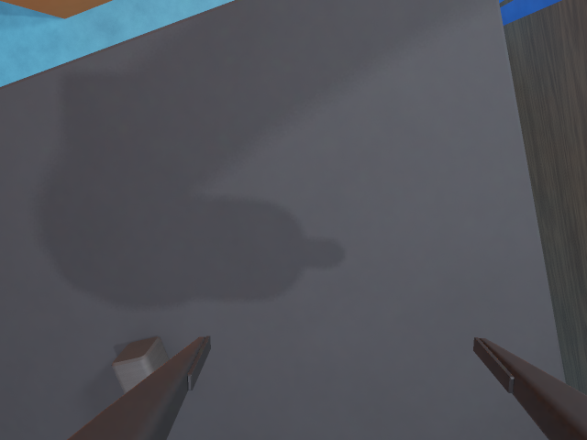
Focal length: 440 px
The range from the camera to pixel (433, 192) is 26 cm.
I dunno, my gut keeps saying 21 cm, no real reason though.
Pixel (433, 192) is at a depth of 26 cm.
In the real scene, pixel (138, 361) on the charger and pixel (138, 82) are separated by 17 cm, point to point.
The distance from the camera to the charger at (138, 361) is 28 cm.
